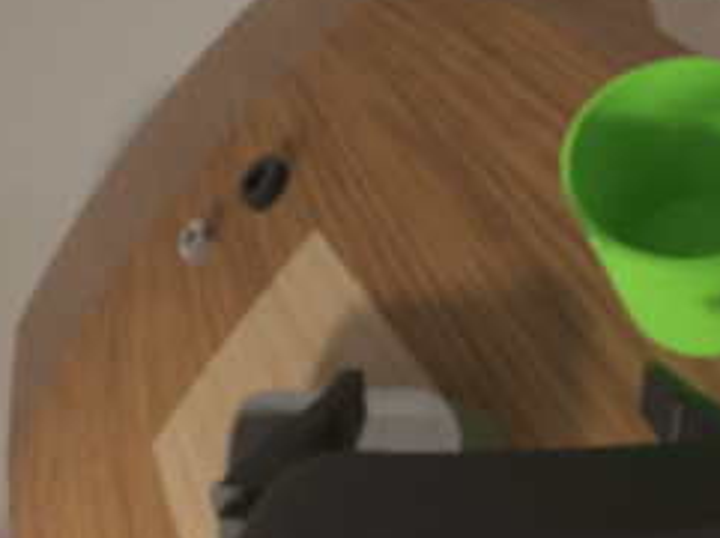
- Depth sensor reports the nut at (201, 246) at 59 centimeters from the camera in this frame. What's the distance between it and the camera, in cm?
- 59 centimeters
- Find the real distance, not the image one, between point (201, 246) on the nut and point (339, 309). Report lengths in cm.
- 24.7 centimeters
